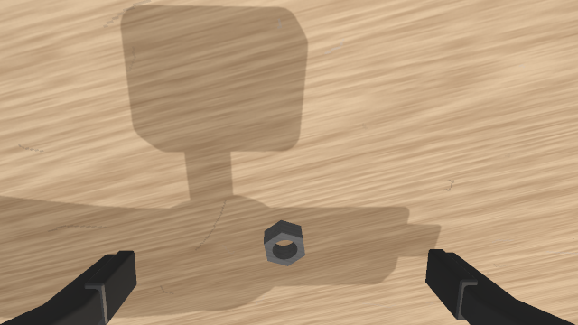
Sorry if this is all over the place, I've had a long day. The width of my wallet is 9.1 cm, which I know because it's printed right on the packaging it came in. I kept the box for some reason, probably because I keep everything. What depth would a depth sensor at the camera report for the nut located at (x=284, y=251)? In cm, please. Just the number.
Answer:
14
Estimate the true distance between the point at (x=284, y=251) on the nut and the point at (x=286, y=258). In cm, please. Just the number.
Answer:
0.5
